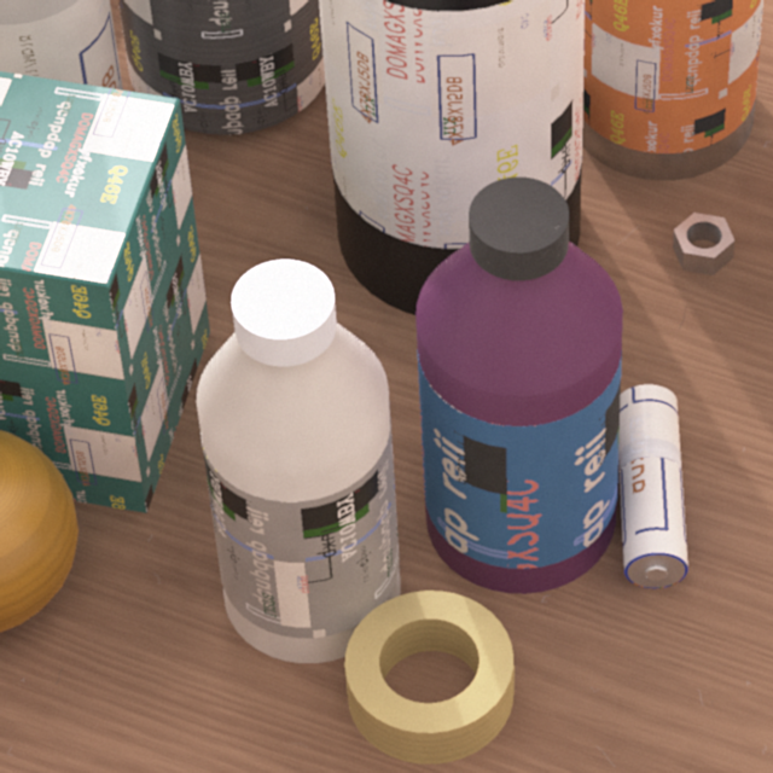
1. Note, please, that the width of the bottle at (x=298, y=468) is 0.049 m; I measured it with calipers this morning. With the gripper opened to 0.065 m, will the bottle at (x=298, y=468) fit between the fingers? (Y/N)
Y
